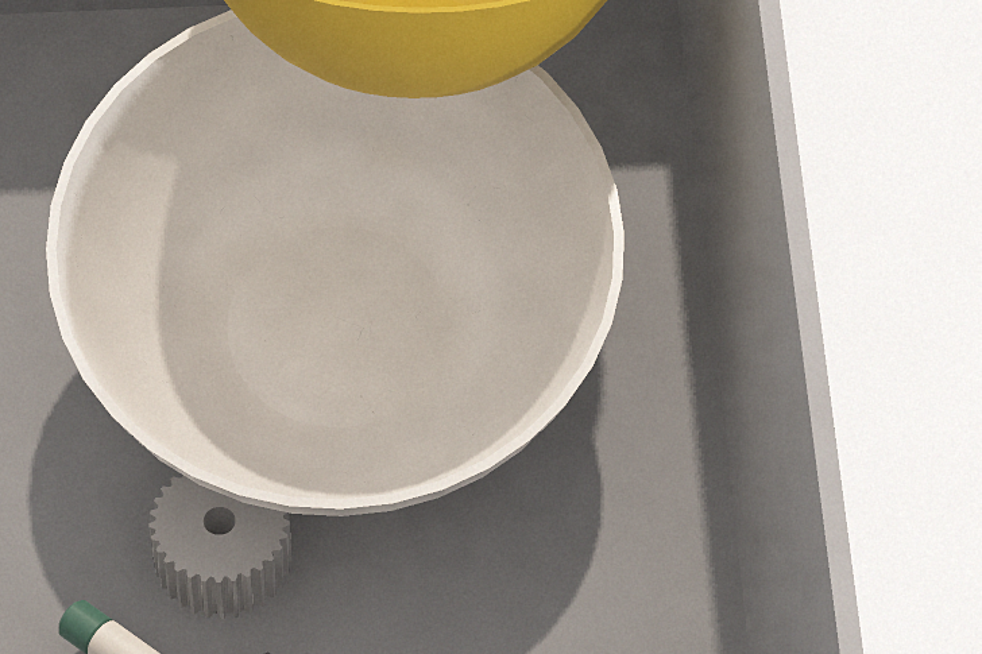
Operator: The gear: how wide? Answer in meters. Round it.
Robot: approx. 0.04 meters
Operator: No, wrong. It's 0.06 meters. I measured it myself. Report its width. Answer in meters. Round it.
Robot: 0.06 meters
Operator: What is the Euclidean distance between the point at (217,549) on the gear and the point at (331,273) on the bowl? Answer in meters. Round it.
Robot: approx. 0.14 meters
